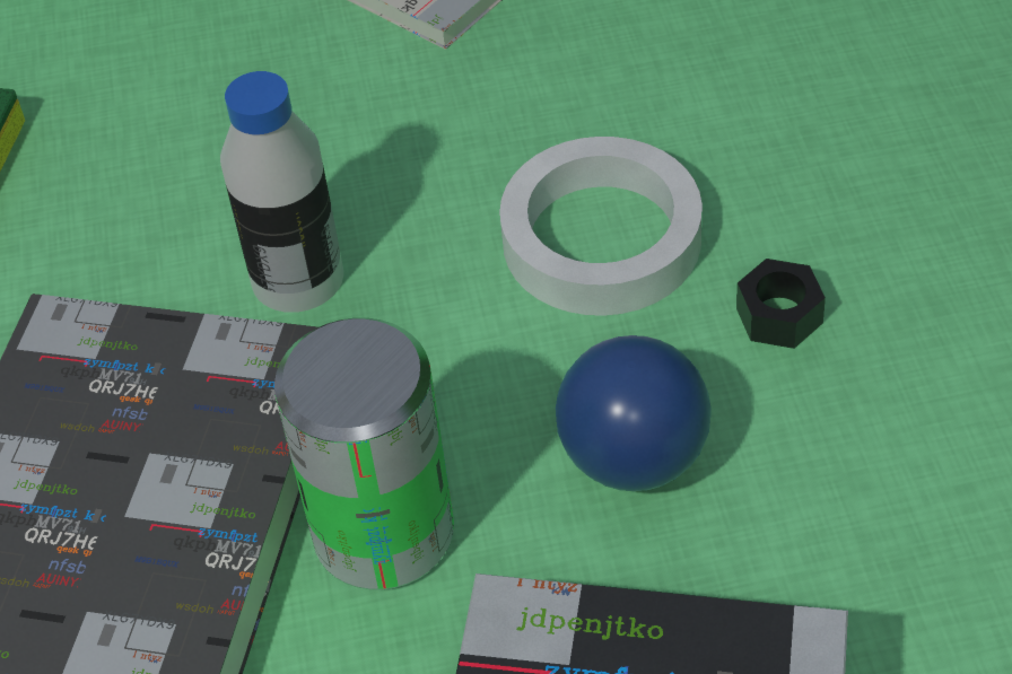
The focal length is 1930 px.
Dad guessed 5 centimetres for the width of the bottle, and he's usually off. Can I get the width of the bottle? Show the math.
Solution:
Distance from the camera ≈ 93.9 cm
Edges: (231, 201), (326, 181)
Size in pixels = sqrt((326 - 231)^2 + (201 - 181)^2) = 97 px
Real size = distance from the camera * size in pixels / focal length = 93.9 * 97 / 1930 = 4.7 cm
